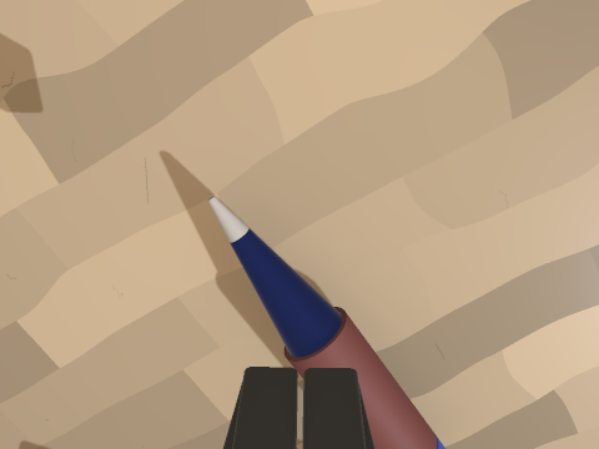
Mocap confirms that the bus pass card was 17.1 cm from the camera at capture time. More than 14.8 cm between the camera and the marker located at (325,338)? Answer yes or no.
No

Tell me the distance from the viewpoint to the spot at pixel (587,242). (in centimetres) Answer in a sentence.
I'd estimate 13.1 cm.

